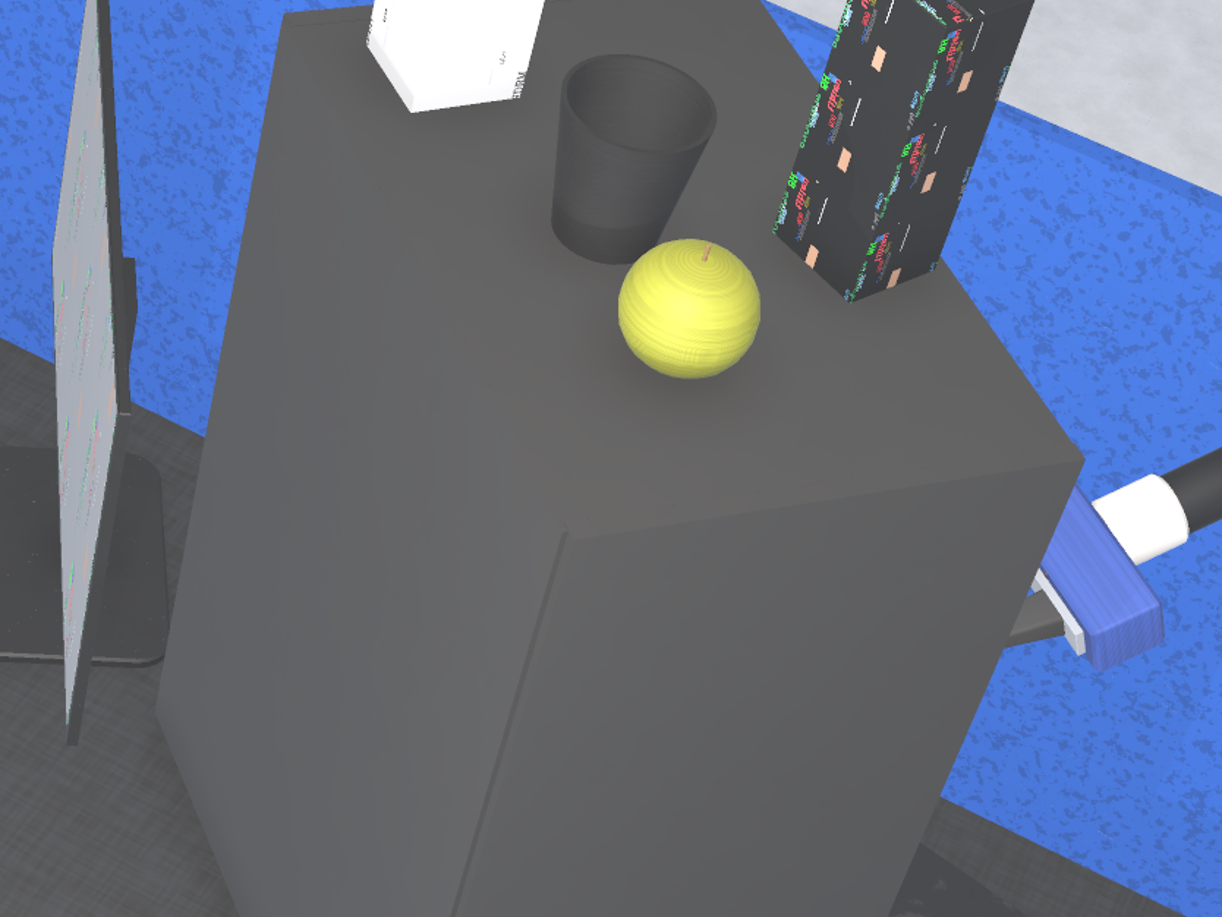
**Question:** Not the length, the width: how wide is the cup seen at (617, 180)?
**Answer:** Approx. 8 cm

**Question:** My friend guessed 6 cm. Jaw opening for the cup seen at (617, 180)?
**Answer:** Approx. 8 cm

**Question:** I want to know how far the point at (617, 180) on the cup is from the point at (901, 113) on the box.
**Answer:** Approx. 16 cm

